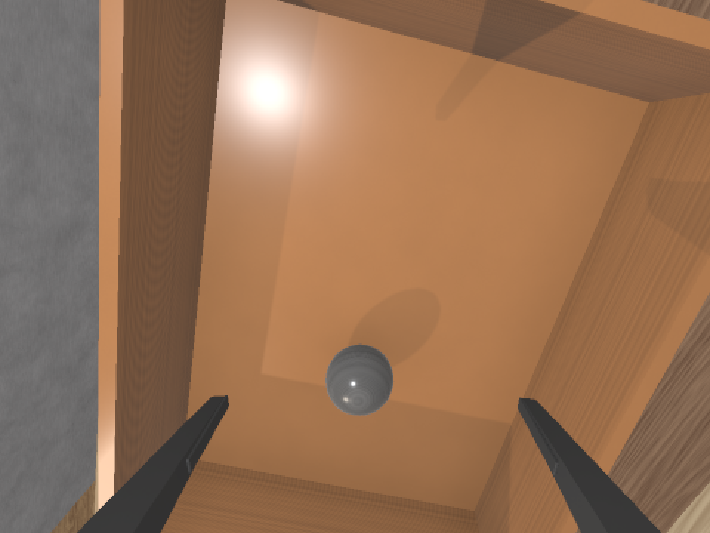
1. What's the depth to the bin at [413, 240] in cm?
21
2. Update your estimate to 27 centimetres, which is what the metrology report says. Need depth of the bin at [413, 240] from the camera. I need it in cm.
27
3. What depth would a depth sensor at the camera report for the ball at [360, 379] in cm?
25.5
